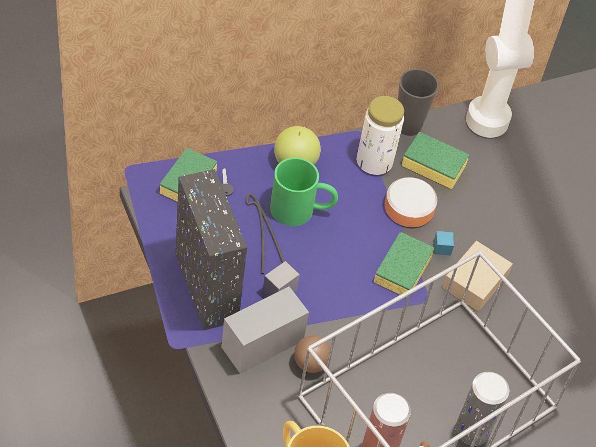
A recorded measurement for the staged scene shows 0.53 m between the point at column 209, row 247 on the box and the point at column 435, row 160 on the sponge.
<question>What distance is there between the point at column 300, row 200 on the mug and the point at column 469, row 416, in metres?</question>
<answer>About 0.45 m</answer>
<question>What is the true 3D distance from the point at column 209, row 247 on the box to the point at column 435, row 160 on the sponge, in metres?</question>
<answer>0.53 m</answer>
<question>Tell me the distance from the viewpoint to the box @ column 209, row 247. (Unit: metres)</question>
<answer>About 1.86 m</answer>
